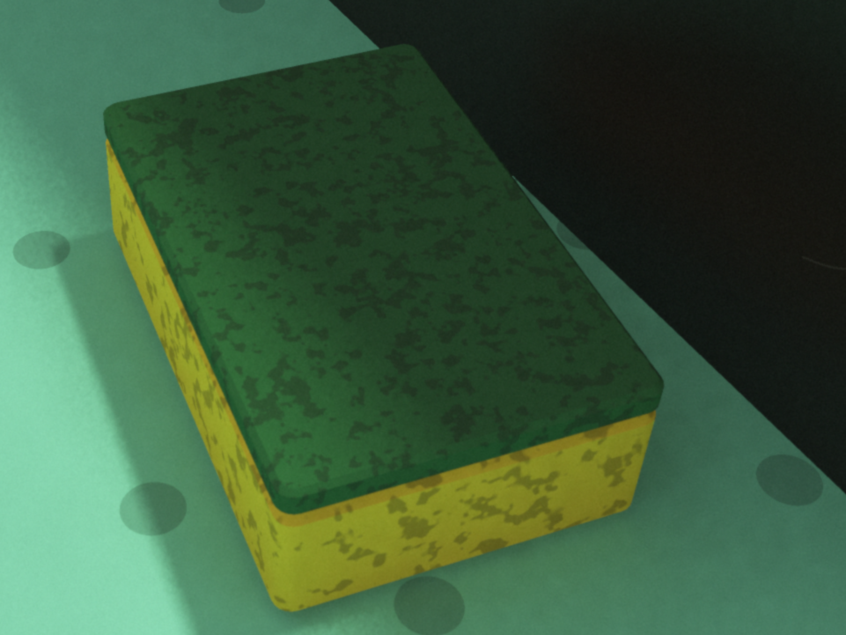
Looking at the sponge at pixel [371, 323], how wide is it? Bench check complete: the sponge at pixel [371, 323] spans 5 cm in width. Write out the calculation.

True span ~ 5.0 cm (given)
There's nothing to calculate: the width is 5.0 cm.
